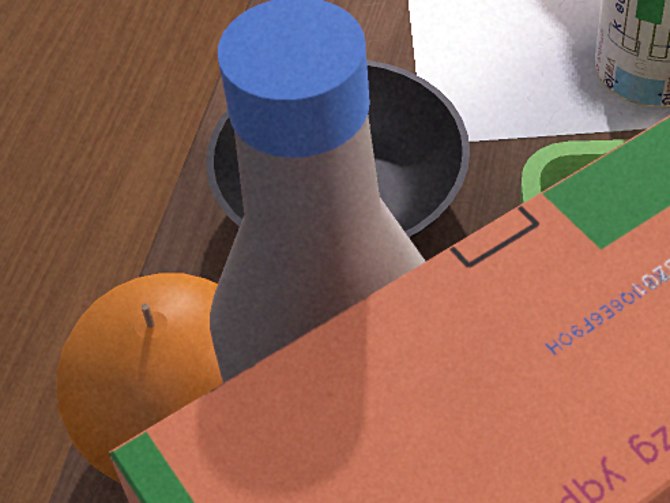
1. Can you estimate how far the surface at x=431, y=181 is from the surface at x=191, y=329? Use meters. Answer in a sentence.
In the real scene, the surface at x=191, y=329 and the surface at x=431, y=181 are separated by 0.146 metres, point to point.
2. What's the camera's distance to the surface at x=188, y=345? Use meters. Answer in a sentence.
The z-distance from the camera to the surface at x=188, y=345 is 0.416 metres.
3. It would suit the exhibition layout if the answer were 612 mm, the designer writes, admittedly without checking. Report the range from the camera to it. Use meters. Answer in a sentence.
The depth of the surface at x=188, y=345 is 0.416 metres.
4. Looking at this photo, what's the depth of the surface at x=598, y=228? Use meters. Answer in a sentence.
The range from the camera to the surface at x=598, y=228 is 0.264 metres.
